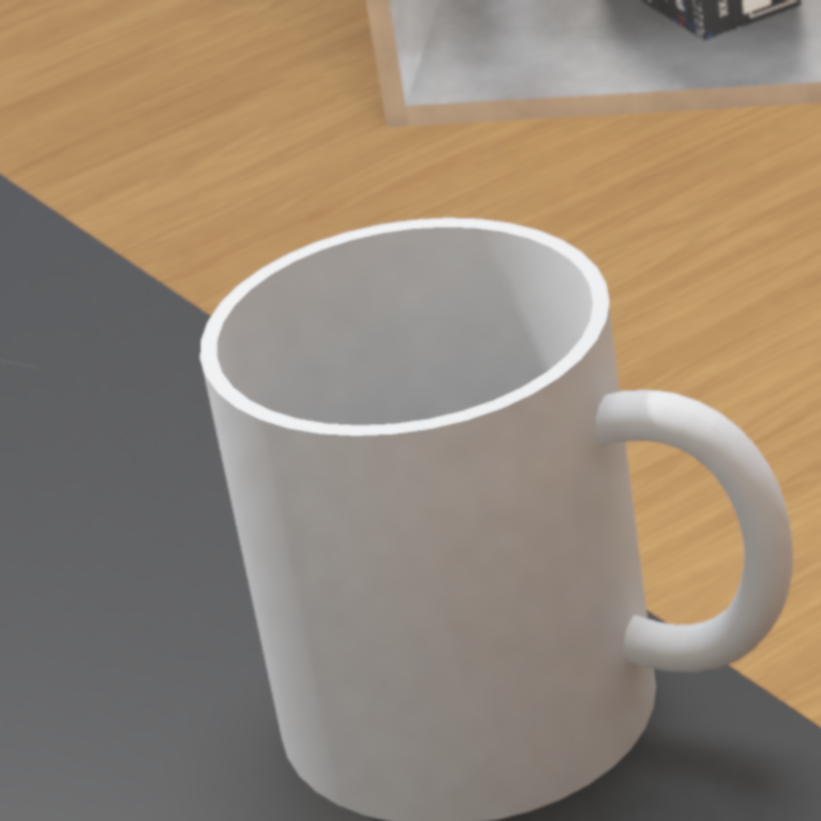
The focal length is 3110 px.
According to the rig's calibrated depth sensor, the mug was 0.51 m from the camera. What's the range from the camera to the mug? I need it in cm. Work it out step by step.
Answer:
Depth ~ 51.0 cm (from the question)
So the depth is 51.0 cm.
